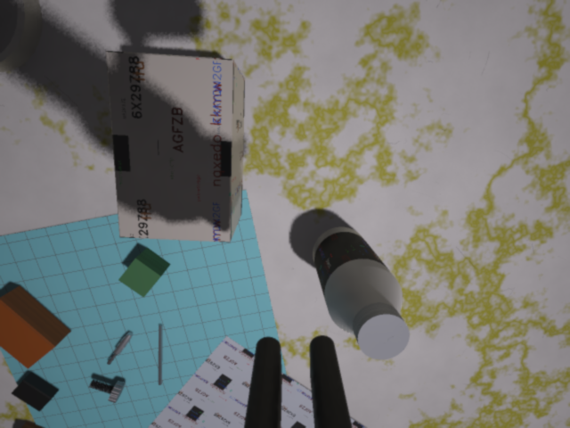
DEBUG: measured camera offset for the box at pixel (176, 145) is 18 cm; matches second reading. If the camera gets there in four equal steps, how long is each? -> 4.5 cm
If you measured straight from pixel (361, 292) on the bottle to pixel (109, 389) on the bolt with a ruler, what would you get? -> 25.5 cm
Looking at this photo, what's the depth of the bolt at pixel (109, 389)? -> 29 cm
